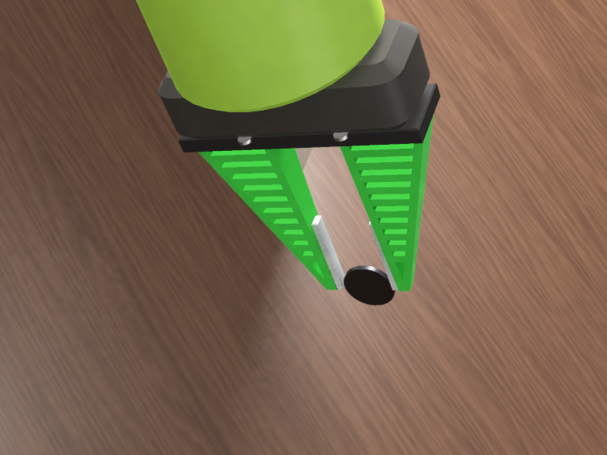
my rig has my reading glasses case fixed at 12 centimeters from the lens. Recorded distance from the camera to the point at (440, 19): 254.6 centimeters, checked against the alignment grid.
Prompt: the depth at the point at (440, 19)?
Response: 254.6 centimeters

